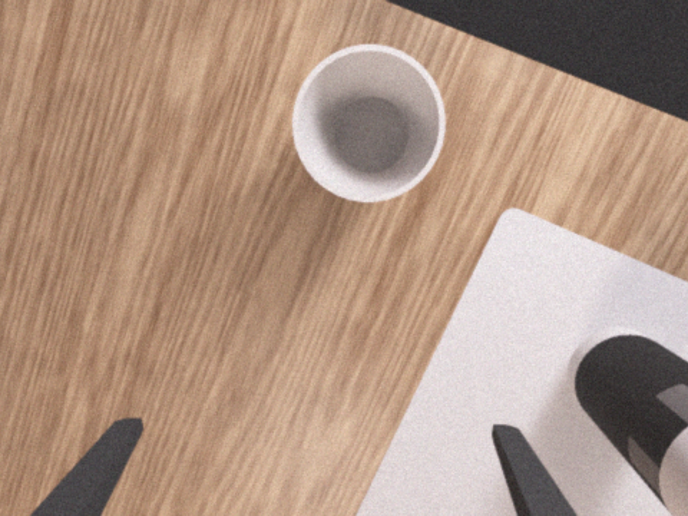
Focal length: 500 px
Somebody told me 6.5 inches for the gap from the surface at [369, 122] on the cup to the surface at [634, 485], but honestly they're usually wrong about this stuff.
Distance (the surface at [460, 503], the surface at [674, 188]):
11 inches
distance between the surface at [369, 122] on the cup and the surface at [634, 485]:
13.2 inches
